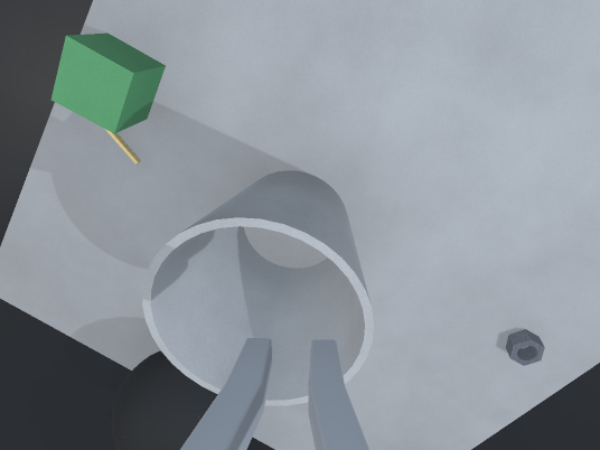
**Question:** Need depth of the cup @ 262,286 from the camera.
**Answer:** 8.1 inches

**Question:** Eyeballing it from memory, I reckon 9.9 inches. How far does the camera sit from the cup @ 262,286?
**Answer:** 8.1 inches

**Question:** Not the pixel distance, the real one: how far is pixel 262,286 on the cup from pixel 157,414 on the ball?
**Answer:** 3.1 inches

